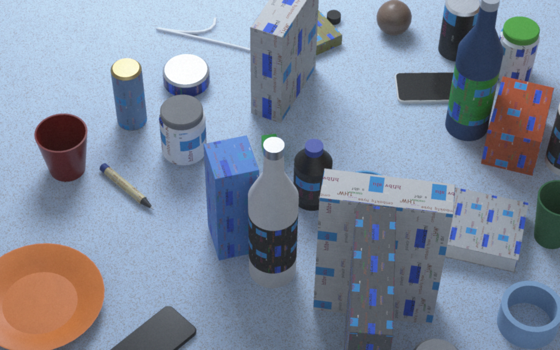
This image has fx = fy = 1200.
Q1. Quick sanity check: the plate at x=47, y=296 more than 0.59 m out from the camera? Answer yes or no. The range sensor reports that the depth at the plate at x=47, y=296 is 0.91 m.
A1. yes

